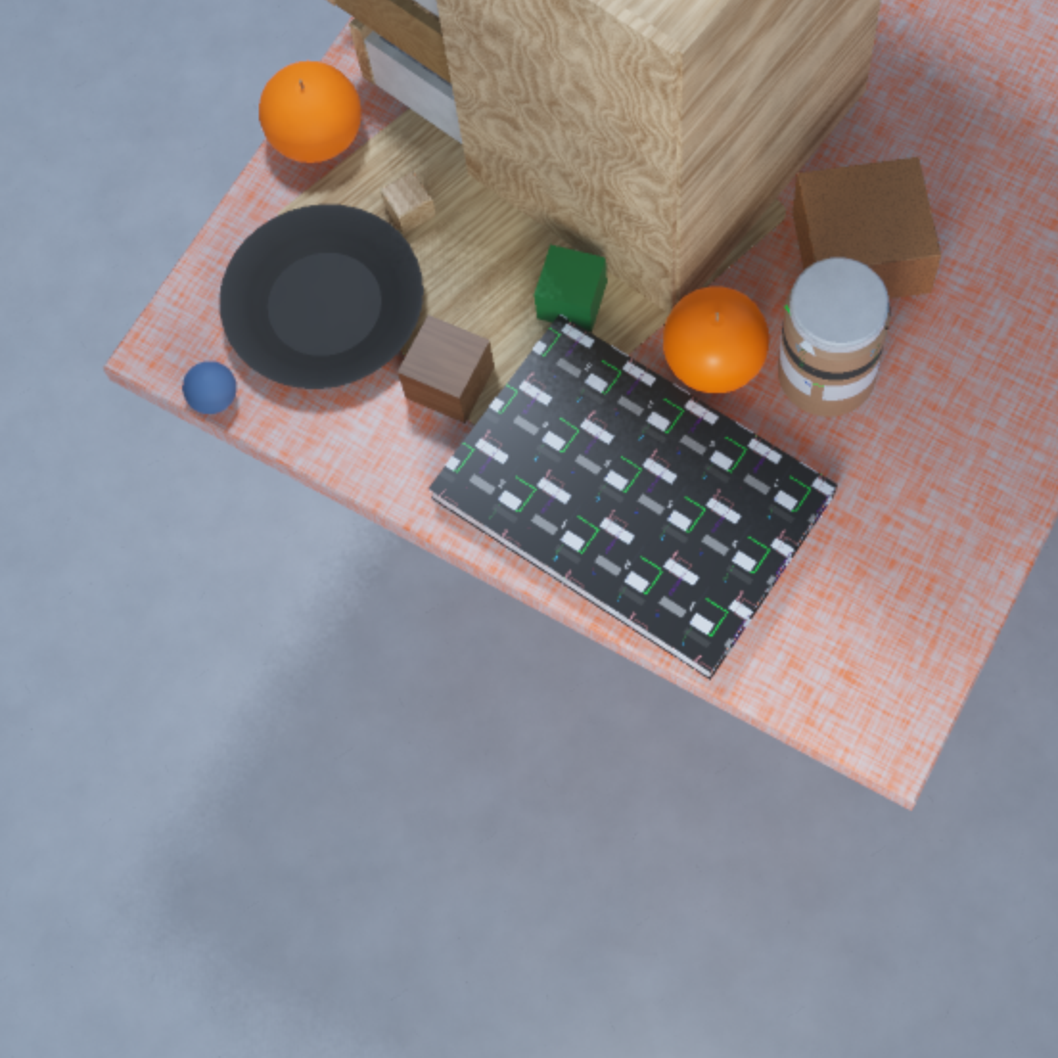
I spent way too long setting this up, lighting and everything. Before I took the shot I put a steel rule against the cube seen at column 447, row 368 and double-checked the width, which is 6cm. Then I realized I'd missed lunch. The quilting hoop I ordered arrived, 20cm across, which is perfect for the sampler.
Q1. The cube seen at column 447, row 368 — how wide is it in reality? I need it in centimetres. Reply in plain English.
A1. 6cm

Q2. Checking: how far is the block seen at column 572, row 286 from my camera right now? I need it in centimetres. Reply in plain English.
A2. The camera is 158cm from the block seen at column 572, row 286.

